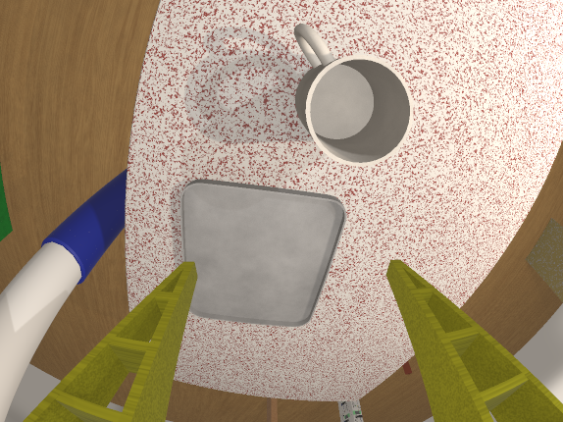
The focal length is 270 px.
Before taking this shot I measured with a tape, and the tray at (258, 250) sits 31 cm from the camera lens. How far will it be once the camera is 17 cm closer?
14 cm
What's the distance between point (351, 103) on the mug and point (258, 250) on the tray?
19.2 cm
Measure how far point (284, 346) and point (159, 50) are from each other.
45.7 cm
